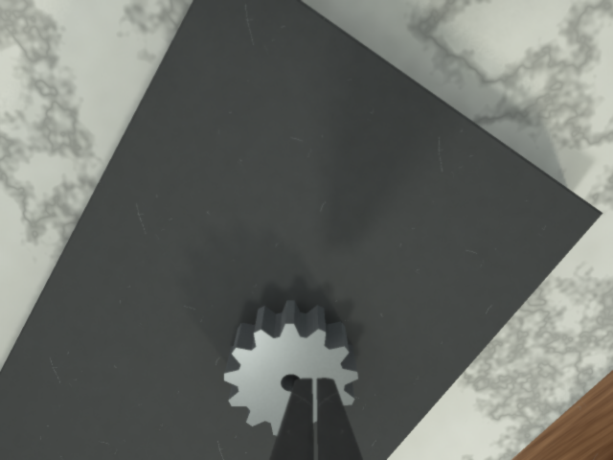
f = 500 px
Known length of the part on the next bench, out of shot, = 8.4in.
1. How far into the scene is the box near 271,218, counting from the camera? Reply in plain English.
The z-distance from the camera to the box near 271,218 is 6.1in.
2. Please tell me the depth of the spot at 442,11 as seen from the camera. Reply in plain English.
The distance between the lens and the spot at 442,11 is 6.1in.
